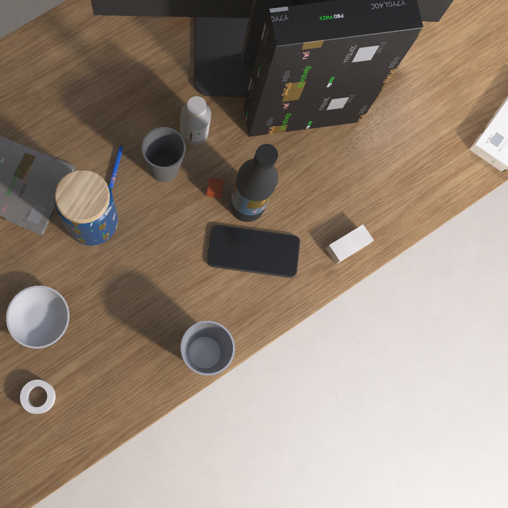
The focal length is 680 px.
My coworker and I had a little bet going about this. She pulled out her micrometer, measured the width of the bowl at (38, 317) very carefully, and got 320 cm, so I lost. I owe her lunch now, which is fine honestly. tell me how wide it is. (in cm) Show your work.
320 cm can't be right, so I'll go by the picture.
Depth ≈ 107.9 cm
Edges: (6, 317), (69, 317)
Size in pixels = 69 − 6 = 63 px
Physical size = depth × size in pixels / focal length = 107.9 × 63 / 680 = 10.0 cm
